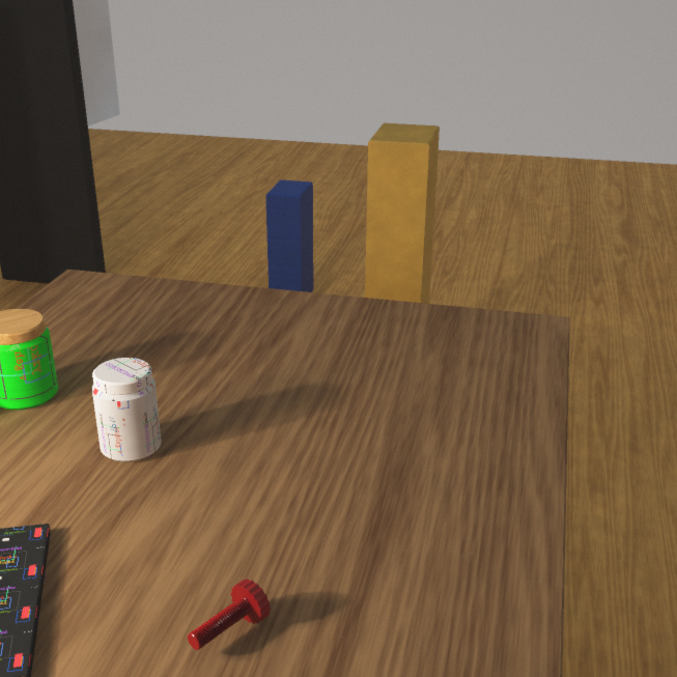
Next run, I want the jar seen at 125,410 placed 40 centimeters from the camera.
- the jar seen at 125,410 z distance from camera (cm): 100
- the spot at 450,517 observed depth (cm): 94
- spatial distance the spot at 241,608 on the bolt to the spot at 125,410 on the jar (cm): 30
